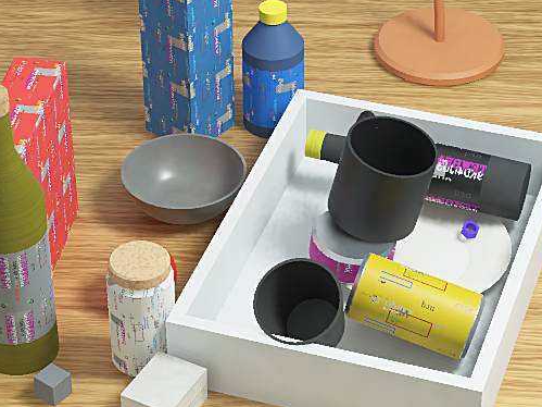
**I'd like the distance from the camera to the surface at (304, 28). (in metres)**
2.3 m

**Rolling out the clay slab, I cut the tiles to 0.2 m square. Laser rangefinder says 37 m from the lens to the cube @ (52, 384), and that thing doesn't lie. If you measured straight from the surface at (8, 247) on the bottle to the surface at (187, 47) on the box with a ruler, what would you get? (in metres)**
0.39 m

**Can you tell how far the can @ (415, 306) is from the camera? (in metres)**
1.79 m

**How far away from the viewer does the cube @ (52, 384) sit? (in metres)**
It looks closer to 1.78 m, so I'd double-check that 37 m.

